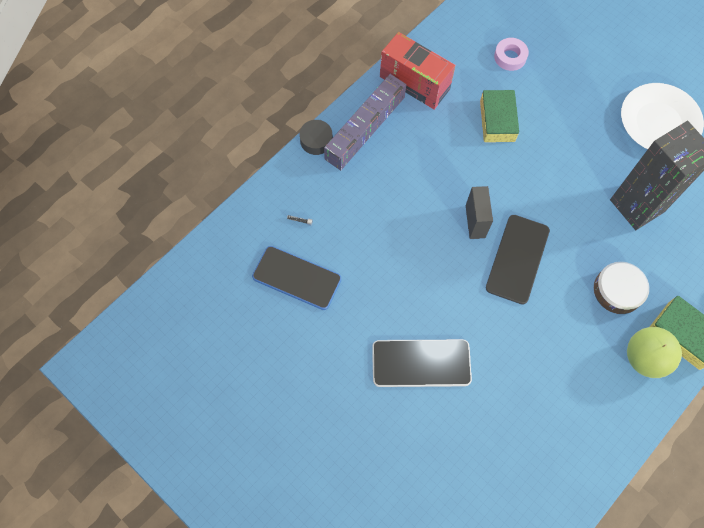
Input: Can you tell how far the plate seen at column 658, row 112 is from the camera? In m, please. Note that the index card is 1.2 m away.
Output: 1.42 m
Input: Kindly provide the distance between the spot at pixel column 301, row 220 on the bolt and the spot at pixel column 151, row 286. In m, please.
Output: 0.28 m
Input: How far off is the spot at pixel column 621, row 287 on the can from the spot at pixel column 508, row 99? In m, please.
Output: 0.4 m
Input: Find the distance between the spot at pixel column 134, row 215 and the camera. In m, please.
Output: 2.02 m
